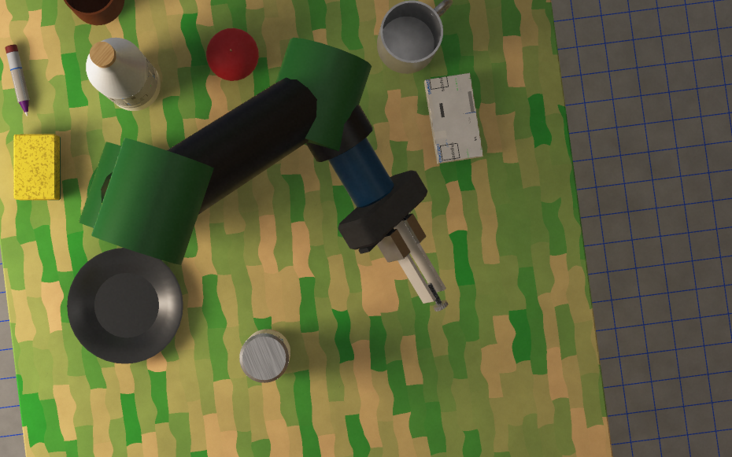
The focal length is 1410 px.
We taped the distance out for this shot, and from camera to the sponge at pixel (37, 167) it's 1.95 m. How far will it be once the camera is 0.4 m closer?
Going by the figure you gave, it's 1.55 m.
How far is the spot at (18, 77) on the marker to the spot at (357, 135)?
I get 0.56 m.
